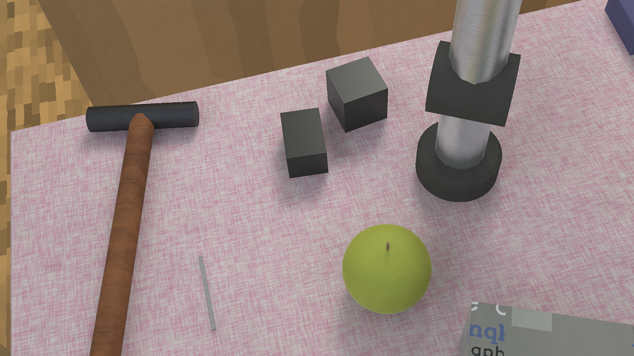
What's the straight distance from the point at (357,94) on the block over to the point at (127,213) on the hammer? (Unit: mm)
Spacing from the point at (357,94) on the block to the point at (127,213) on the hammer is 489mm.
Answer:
489mm
